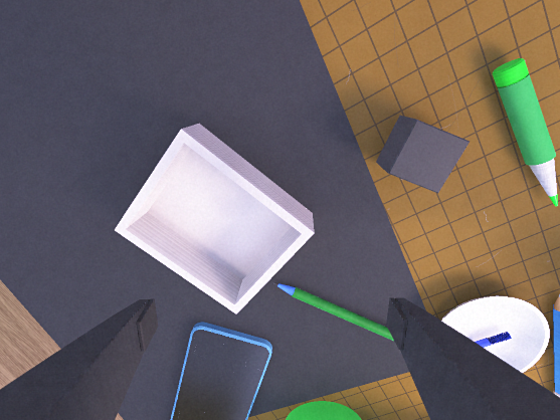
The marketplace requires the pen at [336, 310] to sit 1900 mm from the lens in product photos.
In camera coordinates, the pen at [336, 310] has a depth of 249 mm.
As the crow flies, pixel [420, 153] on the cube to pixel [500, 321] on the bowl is 163 mm.
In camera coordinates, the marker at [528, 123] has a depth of 187 mm.
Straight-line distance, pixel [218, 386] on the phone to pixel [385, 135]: 255 mm.
